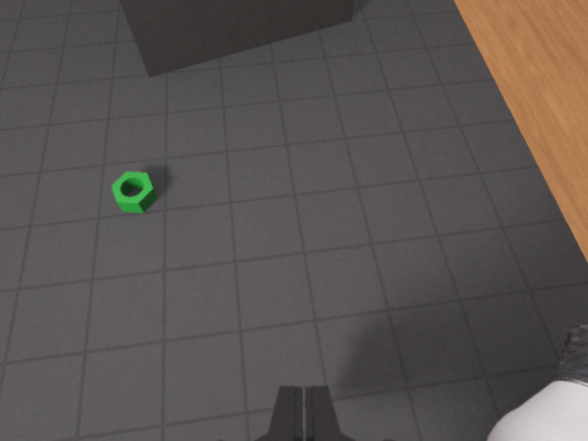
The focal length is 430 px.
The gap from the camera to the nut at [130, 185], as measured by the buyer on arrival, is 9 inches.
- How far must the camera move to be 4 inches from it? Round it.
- That comes to 5 inches.
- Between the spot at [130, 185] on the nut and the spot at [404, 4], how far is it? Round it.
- 9 inches
